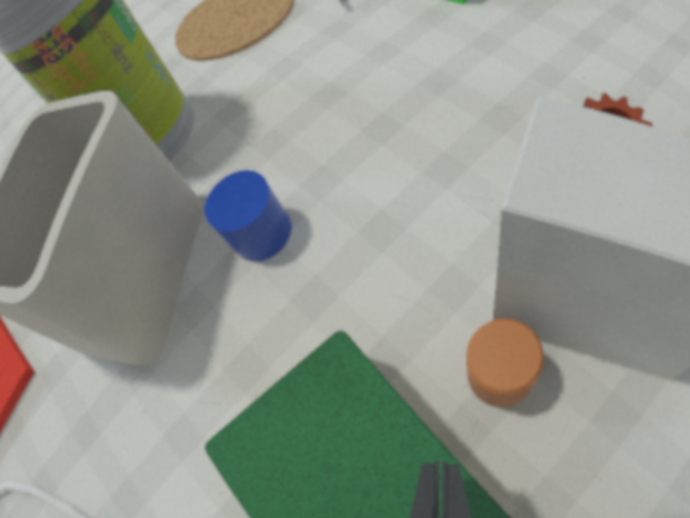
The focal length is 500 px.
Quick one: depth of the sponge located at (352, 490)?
14.2cm

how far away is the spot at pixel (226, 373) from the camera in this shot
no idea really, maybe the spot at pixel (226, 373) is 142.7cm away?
20.7cm

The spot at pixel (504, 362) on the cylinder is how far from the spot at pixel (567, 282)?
3.8cm

